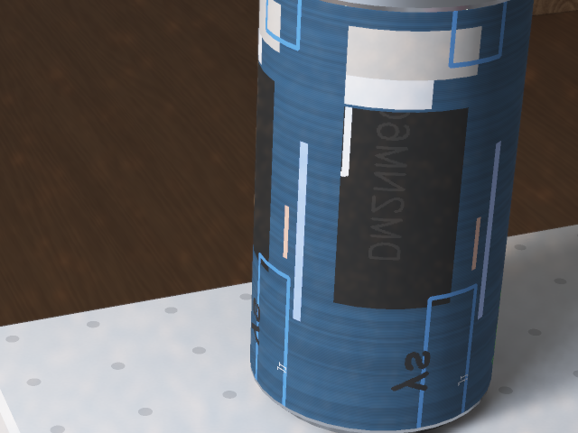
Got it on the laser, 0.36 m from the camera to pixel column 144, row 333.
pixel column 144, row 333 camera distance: 0.36 m
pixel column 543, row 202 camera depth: 1.9 m
